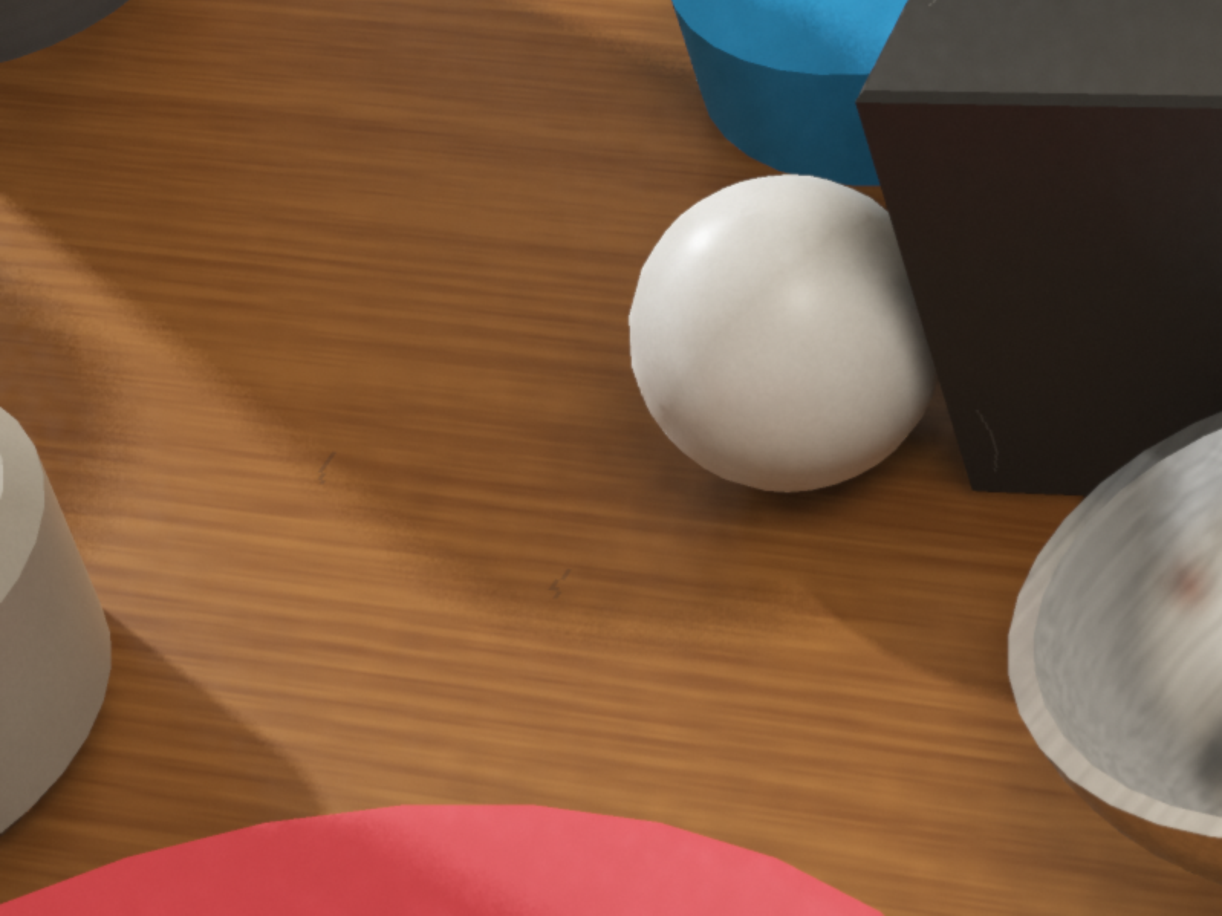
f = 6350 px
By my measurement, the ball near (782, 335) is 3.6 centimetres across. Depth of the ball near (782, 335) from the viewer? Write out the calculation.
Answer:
True span = 3.6 cm (your figure)
Edge pixels: (636, 379), (911, 296)
Span in pixels = sqrt((911 - 636)^2 + (379 - 296)^2) = 287 px
Depth = focal length * true span / span in pixels = 6350 * 3.6 / 287 = 79.7 cm
